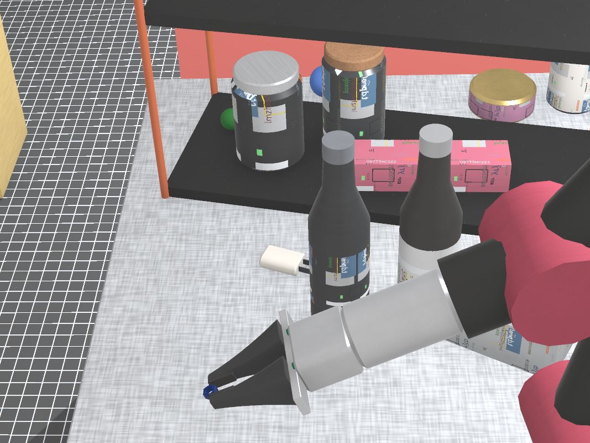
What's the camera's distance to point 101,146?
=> That's 2.536 metres.
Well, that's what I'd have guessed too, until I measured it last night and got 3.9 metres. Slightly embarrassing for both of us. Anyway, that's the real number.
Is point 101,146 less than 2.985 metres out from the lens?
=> No.
